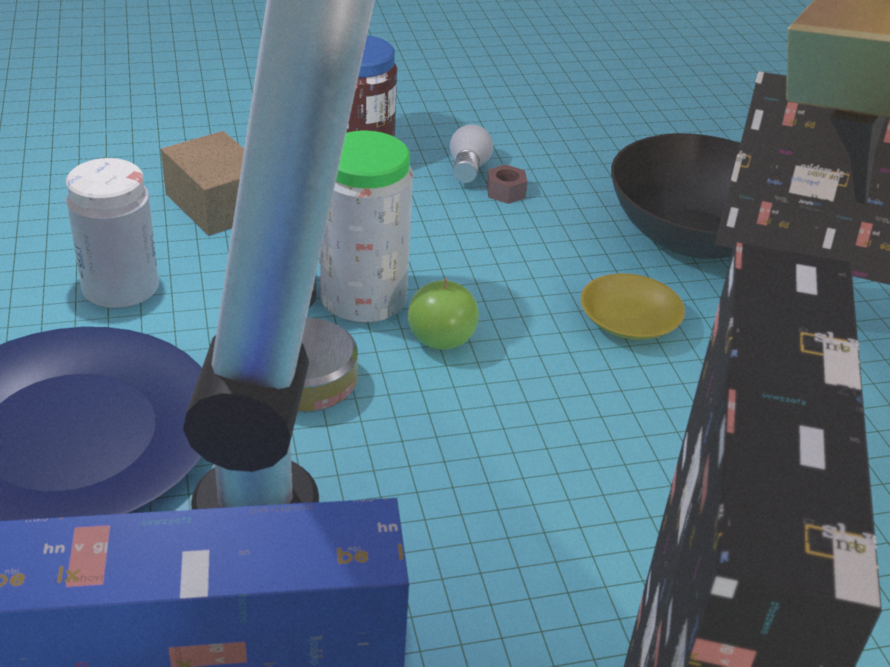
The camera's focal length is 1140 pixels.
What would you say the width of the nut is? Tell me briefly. roughly 1.6 inches
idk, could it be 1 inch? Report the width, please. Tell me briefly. It measures about 1.6 inches.
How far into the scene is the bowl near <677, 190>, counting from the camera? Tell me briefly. The bowl near <677, 190> sits about 46.3 inches away.
